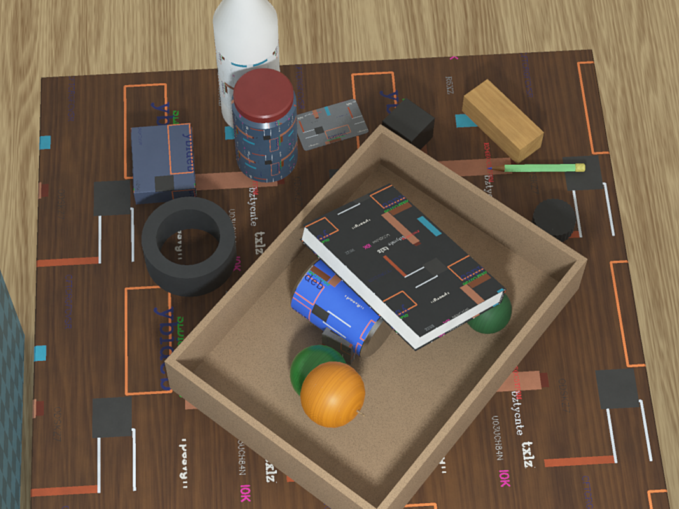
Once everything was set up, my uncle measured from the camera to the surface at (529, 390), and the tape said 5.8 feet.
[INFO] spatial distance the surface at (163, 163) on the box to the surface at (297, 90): 0.6 feet
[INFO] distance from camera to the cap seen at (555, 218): 6.1 feet
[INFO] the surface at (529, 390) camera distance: 5.8 feet
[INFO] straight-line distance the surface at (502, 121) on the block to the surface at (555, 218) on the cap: 0.4 feet
